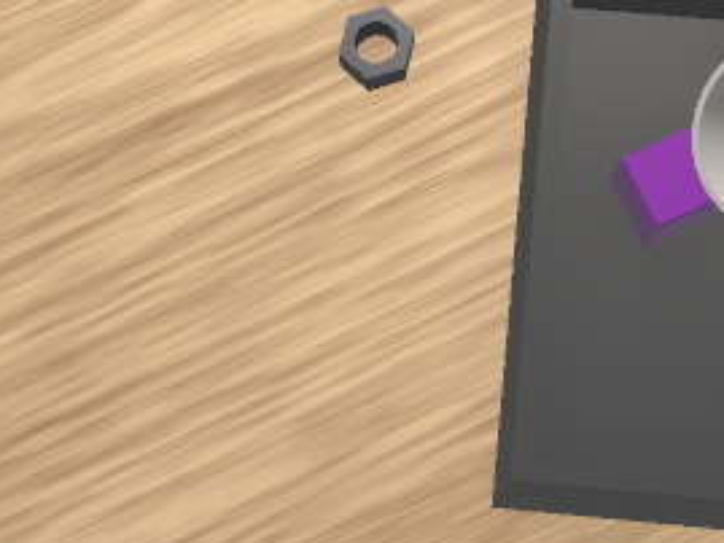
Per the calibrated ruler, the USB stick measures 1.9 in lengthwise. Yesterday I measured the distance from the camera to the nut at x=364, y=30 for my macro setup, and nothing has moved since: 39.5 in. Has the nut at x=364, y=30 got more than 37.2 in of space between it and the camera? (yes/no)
Yes.

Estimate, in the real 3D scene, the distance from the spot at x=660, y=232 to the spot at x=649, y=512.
I get 7.4 in.

